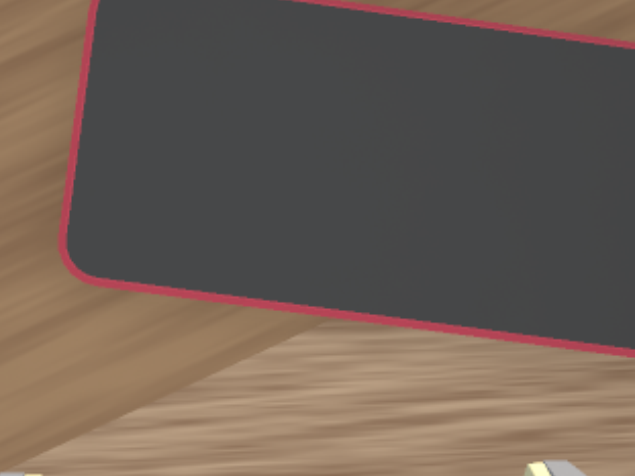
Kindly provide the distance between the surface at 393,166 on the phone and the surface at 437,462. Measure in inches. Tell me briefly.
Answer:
I get 2.7 inches.
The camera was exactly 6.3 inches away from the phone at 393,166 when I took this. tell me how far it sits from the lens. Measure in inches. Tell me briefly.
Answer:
6.3 inches.
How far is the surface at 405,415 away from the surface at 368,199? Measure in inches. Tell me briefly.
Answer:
1.9 inches
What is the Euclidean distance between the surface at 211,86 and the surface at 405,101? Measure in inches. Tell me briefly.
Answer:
Straight line: 1.5 inches.
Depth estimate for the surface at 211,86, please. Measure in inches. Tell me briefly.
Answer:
That's 6 inches.
